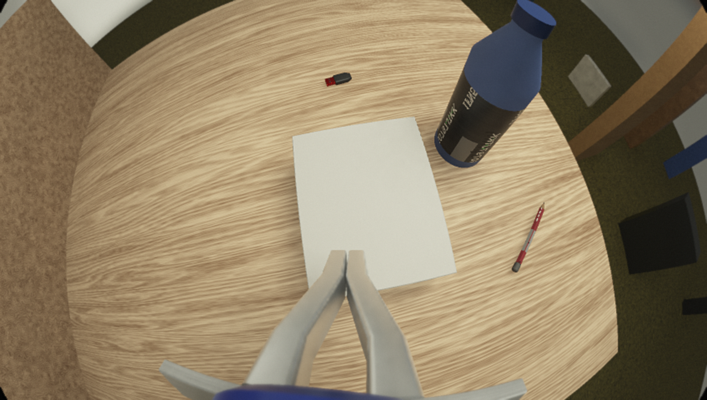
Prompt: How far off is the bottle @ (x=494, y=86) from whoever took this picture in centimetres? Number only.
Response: 14.5

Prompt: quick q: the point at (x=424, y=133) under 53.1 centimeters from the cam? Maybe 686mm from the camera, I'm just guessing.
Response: yes

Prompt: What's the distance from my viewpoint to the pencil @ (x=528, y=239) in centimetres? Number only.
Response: 22.8

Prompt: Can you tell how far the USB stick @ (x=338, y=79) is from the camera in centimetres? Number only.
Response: 30

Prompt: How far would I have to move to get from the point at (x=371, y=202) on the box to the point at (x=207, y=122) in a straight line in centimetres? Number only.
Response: 27.1

